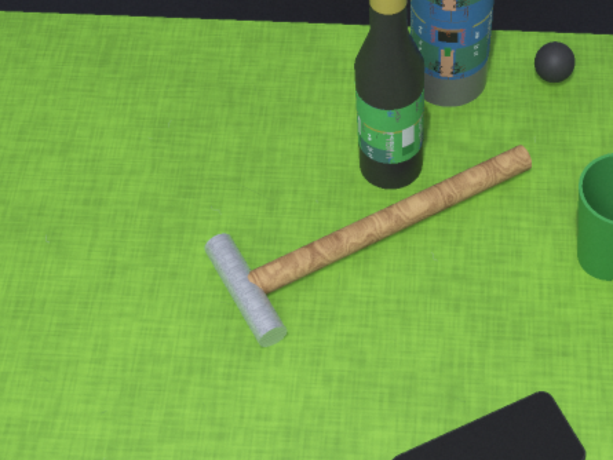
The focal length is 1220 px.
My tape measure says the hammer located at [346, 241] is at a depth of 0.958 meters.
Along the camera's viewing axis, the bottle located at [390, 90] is 0.907 meters out.
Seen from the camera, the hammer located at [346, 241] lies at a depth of 0.958 meters.
